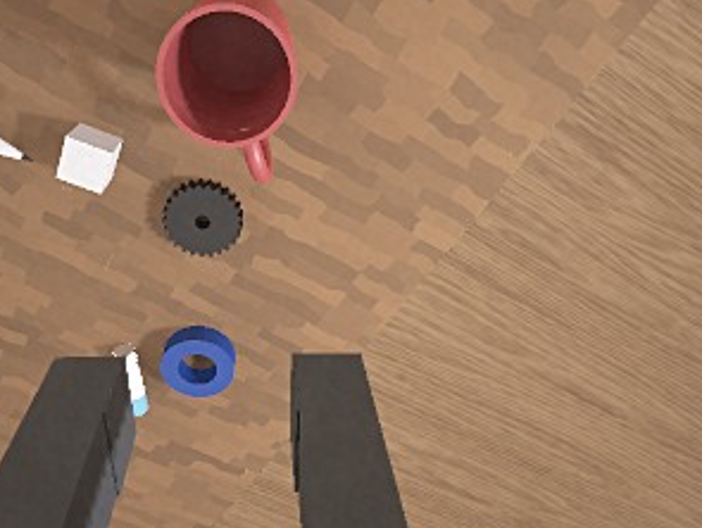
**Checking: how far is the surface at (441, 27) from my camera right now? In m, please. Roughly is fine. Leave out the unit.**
0.36

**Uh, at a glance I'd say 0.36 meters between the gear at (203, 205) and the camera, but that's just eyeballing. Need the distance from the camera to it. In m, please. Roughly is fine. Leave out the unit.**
0.39

